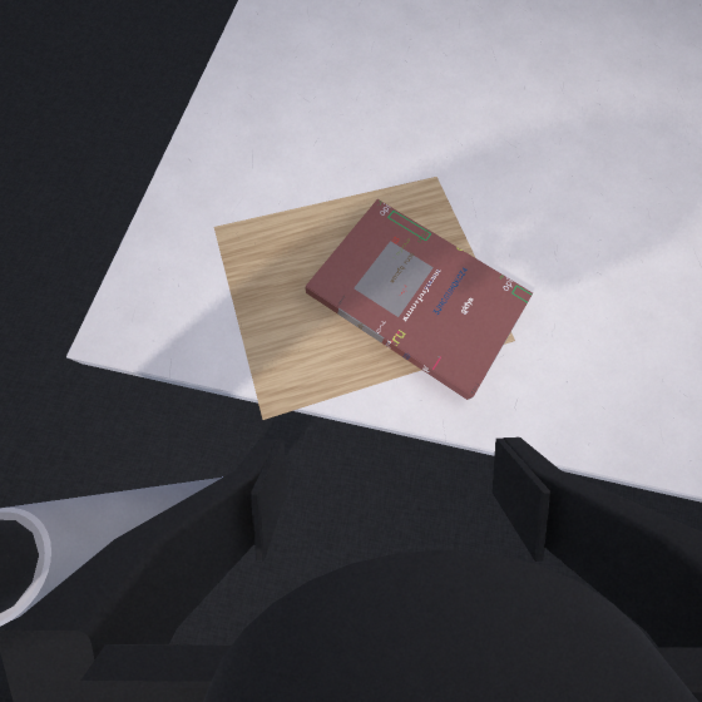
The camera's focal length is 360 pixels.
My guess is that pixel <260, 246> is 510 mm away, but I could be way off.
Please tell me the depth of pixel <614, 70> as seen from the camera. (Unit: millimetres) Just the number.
545
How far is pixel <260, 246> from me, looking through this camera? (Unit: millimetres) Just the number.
416
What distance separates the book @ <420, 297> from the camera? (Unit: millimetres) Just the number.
391
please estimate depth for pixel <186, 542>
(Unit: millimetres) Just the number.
83
